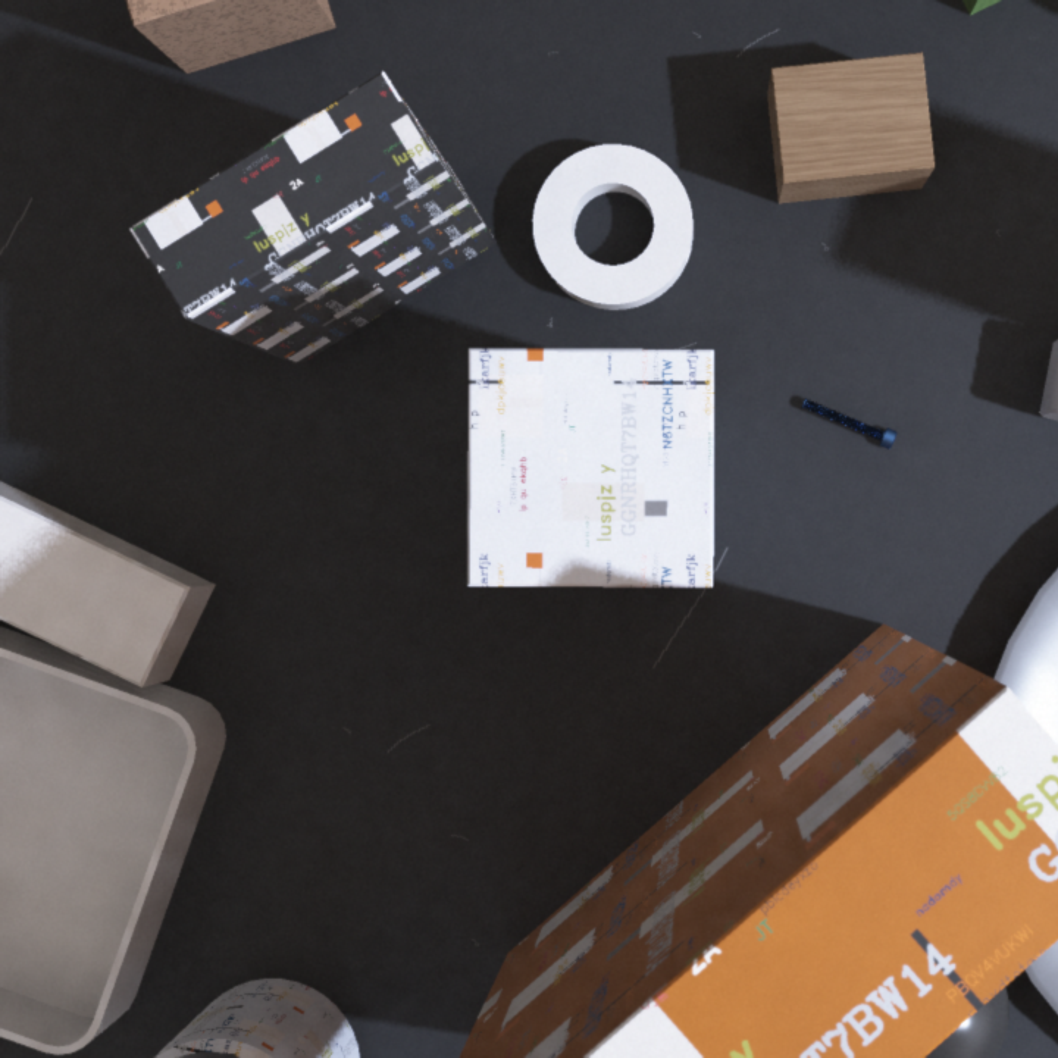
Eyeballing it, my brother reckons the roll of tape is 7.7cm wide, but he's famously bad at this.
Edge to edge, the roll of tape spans 6.1cm.
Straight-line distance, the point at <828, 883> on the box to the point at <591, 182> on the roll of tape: 36.9cm.
